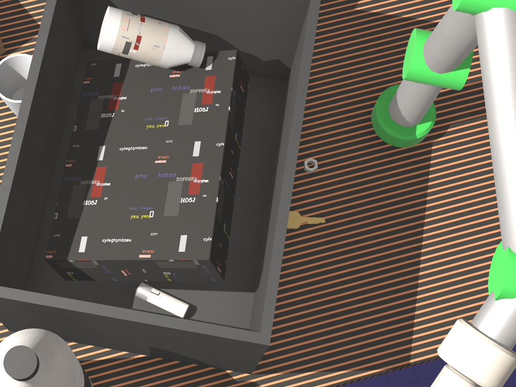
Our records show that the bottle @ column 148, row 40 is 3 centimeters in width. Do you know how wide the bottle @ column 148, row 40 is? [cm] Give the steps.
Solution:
True size ≈ 3.0 cm (as stated)
Answer: 3.0 cm
